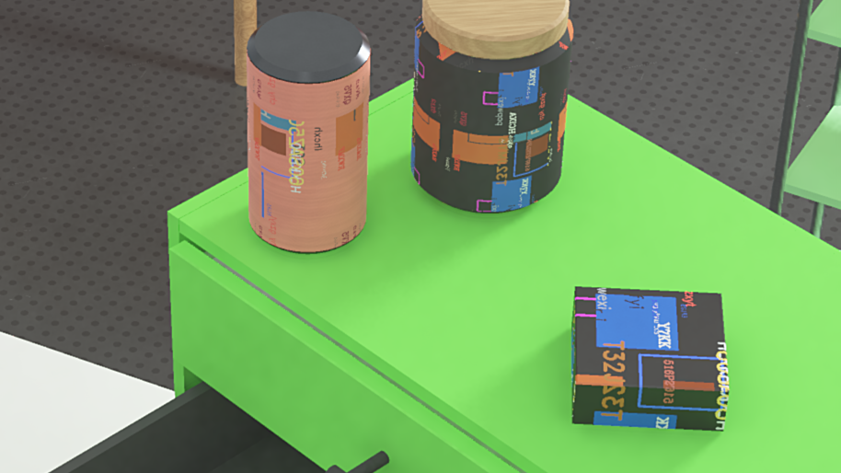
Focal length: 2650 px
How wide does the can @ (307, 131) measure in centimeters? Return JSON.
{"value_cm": 6}
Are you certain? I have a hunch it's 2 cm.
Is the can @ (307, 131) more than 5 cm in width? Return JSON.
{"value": true}
